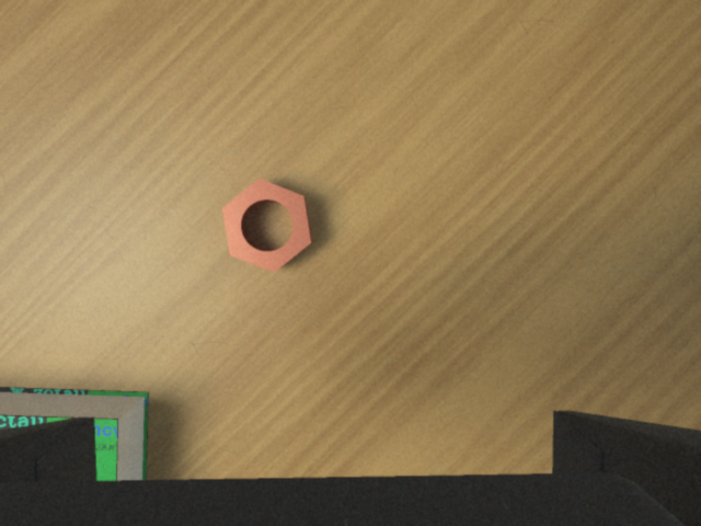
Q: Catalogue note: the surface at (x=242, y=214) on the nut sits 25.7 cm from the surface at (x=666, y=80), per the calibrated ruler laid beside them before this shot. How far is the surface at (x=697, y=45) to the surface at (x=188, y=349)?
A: 34.5 cm
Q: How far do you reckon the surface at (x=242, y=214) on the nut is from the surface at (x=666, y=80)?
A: 25.7 cm
